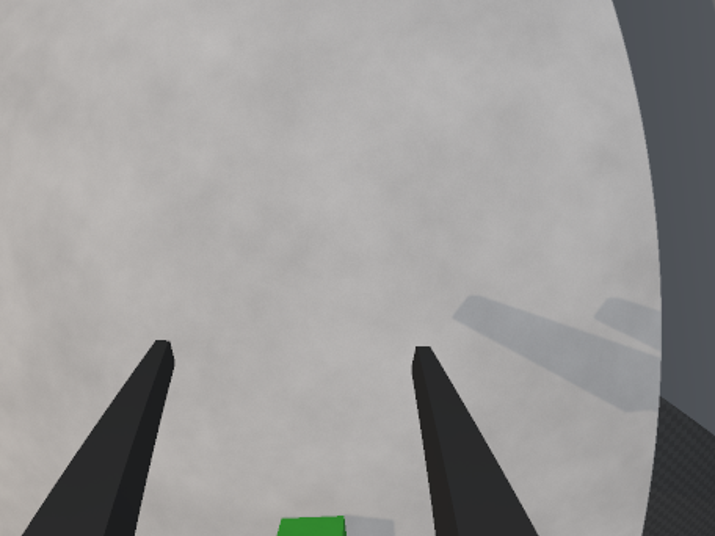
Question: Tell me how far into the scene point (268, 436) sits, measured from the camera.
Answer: 0.249 meters.

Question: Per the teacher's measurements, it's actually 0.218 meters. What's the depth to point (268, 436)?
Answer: 0.218 meters.

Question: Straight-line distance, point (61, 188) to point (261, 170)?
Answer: 0.102 meters.

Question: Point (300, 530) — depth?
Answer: 0.212 meters.

